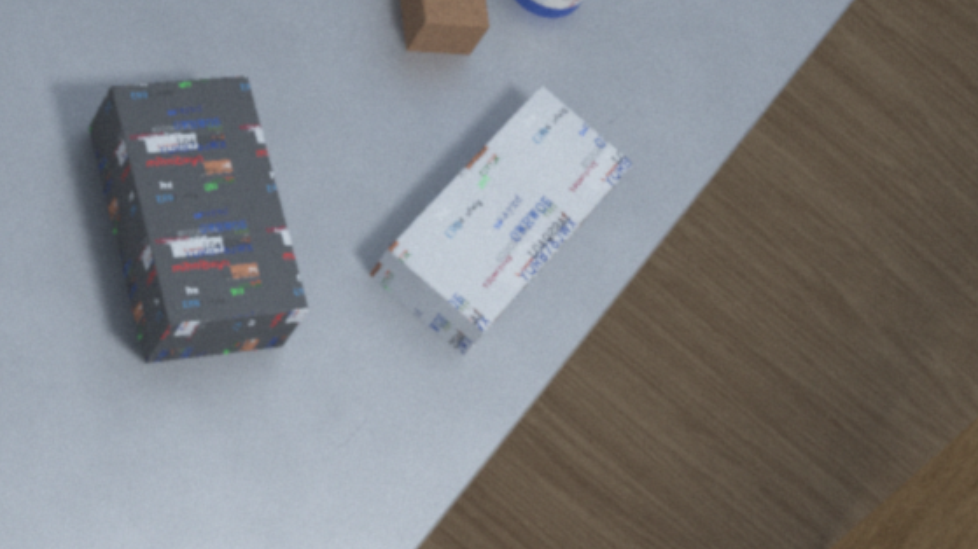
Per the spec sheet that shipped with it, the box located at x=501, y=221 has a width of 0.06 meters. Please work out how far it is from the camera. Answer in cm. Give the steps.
Physical size = 6.0 cm (as stated)
Edge pixels: (455, 178), (546, 259)
Apparent size = √((546 - 455)² + (259 - 178)²) = 122 px
Focal length ≈ 3500 px
Distance = focal length × physical size / apparent size = 3500 × 6.0 / 122 = 172.1 cm
